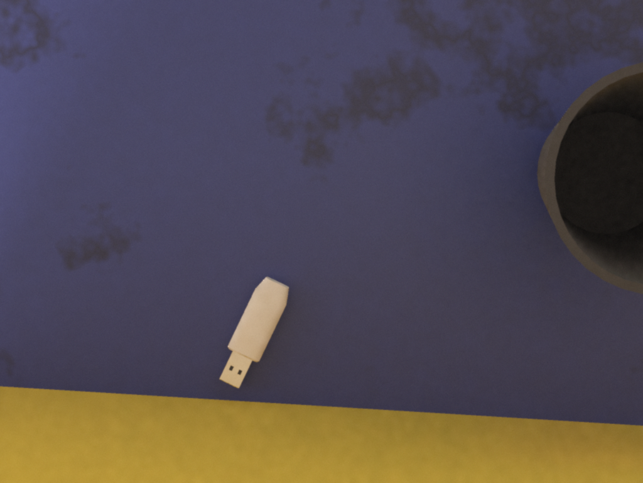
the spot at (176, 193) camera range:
67.5 cm
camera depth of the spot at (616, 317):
67.7 cm
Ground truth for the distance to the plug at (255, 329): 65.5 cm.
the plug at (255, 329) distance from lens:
65.5 cm
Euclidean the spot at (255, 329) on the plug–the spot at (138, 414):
5.9 cm
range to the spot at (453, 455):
57.8 cm
